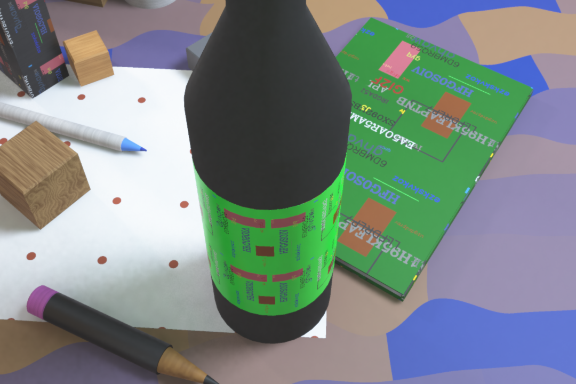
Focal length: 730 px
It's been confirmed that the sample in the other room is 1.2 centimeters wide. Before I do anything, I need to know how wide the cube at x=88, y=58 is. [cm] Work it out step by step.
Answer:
Depth ≈ 56.8 cm
Edge pixels: (70, 64), (108, 51)
Size in the image = √((108 - 70)² + (64 - 51)²) = 40 px
Physical size = depth · size in the image / focal length = 56.8 · 40 / 730 = 3.1 cm
